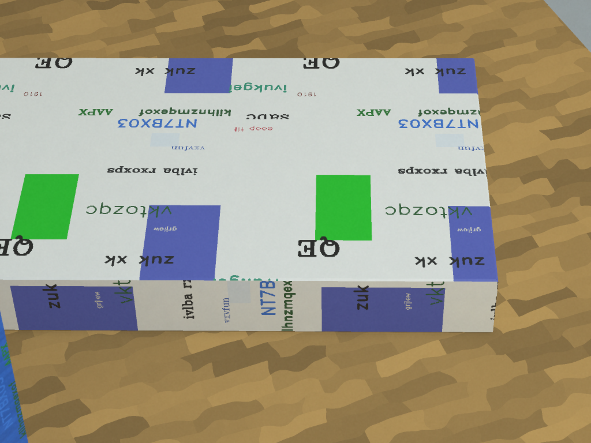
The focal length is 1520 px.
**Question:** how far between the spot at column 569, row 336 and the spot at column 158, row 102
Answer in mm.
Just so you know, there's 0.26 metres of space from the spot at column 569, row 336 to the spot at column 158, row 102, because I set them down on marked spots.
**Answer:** 260 mm

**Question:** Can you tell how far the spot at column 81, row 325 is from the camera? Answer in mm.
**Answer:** approximately 767 mm

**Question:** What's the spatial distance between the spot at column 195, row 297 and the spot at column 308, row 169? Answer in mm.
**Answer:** approximately 99 mm

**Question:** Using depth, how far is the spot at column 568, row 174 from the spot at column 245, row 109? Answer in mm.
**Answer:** approximately 184 mm

